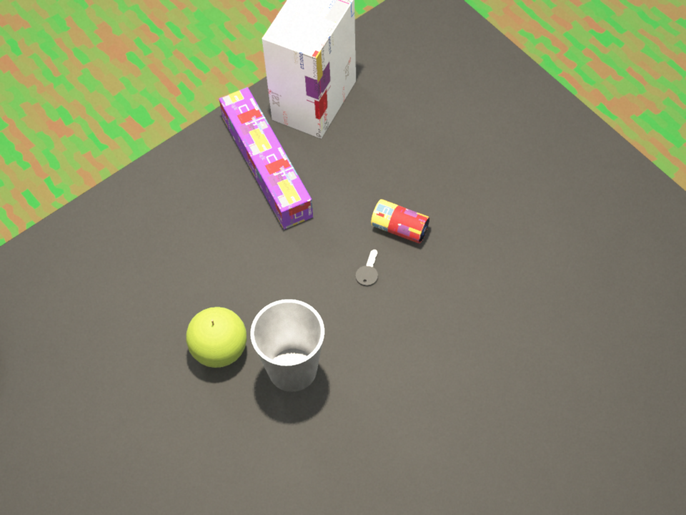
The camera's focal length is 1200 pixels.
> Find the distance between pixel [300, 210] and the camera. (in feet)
4.6 ft.
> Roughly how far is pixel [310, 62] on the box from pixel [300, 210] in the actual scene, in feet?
0.6 ft.
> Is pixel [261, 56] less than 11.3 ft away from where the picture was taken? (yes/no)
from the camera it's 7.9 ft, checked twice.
Yes.
